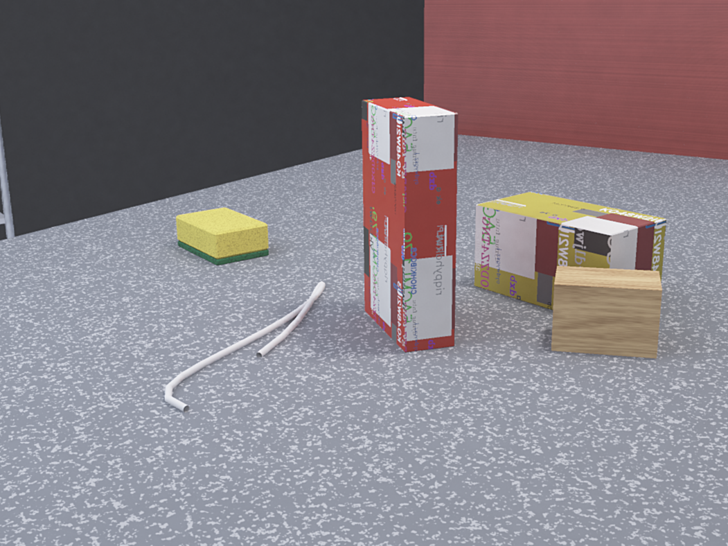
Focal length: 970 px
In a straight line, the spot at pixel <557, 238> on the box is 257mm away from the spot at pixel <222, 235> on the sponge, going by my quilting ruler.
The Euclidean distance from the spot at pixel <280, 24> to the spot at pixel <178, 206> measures 2699mm.
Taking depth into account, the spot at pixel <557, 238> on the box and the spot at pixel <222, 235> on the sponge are 257mm apart.
